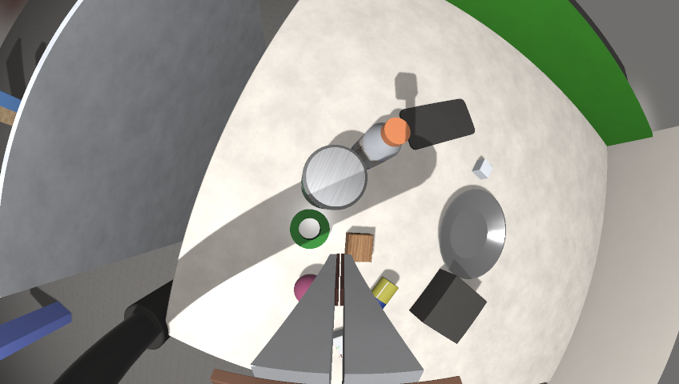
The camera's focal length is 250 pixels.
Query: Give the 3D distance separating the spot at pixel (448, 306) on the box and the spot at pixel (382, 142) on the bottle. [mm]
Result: 281
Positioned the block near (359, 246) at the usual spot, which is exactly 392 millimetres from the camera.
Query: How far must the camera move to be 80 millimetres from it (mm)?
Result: 312
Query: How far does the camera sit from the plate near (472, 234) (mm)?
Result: 455
